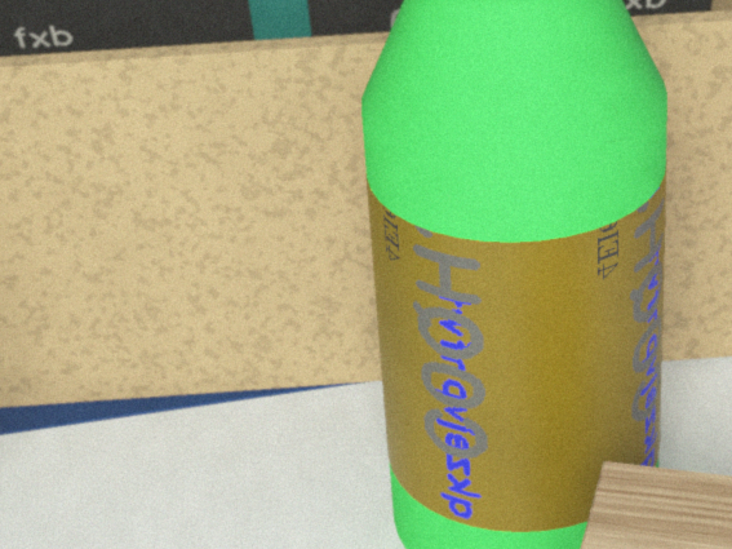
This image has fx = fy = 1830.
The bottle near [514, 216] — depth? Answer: around 274 millimetres
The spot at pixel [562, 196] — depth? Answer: around 273 millimetres
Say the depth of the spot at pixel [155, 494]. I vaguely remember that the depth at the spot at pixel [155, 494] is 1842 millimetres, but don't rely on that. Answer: around 347 millimetres
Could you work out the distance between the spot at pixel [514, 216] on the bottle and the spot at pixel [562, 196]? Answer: around 8 millimetres
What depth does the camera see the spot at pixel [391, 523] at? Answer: around 335 millimetres
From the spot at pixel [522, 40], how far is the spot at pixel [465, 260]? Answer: around 35 millimetres
